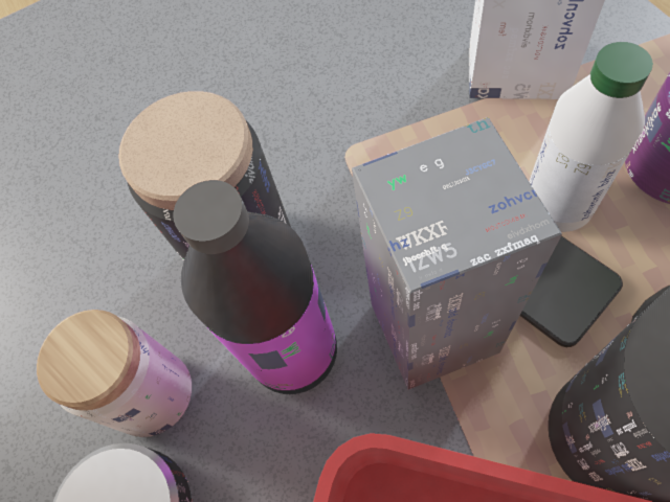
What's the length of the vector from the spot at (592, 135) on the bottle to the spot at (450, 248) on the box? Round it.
16 cm

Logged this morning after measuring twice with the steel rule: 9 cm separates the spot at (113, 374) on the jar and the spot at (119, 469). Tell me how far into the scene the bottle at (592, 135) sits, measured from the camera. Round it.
37 cm

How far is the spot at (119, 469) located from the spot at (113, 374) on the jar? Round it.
9 cm

